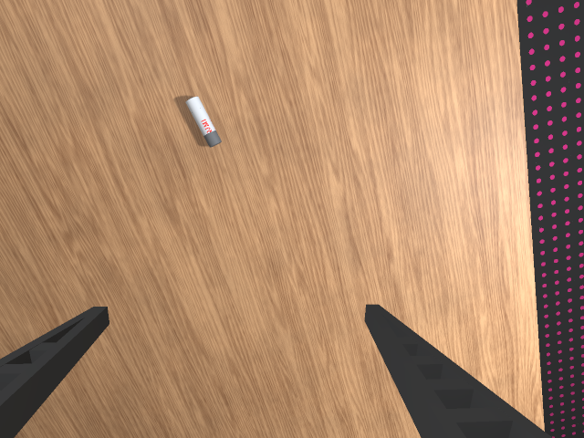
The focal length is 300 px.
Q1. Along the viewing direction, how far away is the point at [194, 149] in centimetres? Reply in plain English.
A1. The point at [194, 149] has a depth from the camera of 33.1 centimetres.

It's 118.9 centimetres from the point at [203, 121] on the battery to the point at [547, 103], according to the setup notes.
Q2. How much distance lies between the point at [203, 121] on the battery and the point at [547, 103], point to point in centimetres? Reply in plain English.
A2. As the crow flies, the point at [203, 121] on the battery to the point at [547, 103] is 118.9 centimetres.

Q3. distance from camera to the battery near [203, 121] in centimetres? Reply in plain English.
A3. The distance from the camera to the battery near [203, 121] is 31 centimetres.

